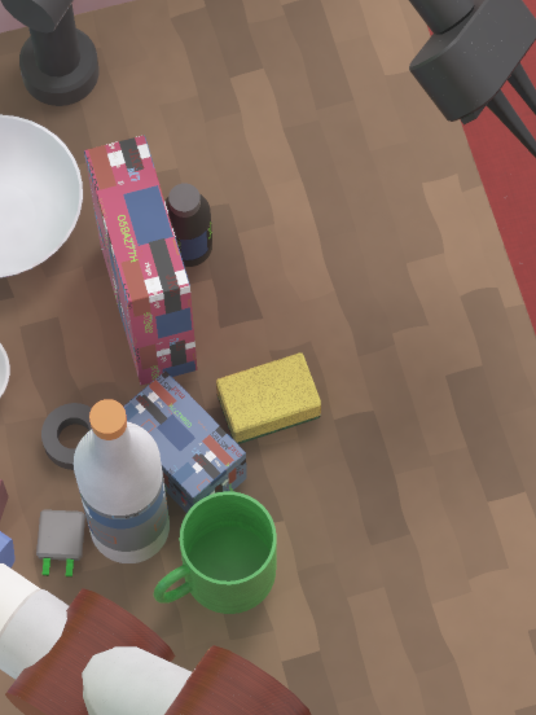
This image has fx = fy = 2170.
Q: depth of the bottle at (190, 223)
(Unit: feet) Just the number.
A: 6.8
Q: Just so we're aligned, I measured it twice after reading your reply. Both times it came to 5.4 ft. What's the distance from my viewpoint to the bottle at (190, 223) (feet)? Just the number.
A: 5.4
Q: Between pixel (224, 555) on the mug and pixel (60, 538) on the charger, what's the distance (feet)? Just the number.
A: 0.4
